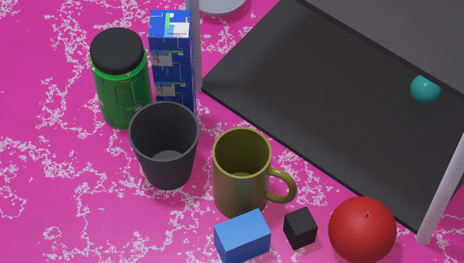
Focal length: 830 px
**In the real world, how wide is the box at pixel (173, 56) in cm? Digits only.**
4.8

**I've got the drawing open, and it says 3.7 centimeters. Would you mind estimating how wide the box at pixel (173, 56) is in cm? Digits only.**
3.7

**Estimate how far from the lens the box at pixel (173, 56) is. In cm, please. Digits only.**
72.8

